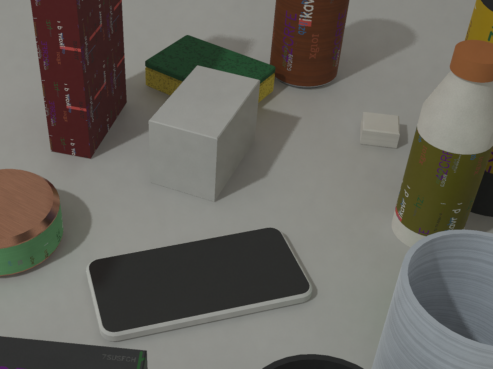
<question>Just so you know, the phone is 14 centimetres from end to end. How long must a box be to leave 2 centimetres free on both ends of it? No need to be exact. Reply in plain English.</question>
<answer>It works out to 18 centimetres.</answer>
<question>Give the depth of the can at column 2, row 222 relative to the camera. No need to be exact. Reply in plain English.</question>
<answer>The camera is separated from the can at column 2, row 222 by 48 centimetres.</answer>
